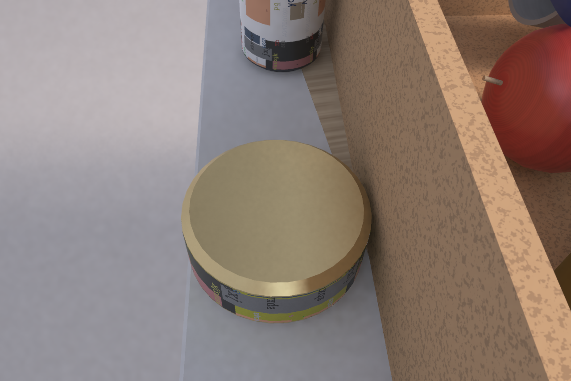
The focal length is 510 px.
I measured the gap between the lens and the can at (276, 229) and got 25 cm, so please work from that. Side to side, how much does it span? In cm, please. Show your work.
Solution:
Distance ≈ 25.0 cm, as given
Endpoints: (182, 231), (370, 231)
Apparent size = 370 − 182 = 188 px
Actual size = distance × apparent size ÷ focal length = 25.0 × 188 ÷ 510 = 9.2 cm
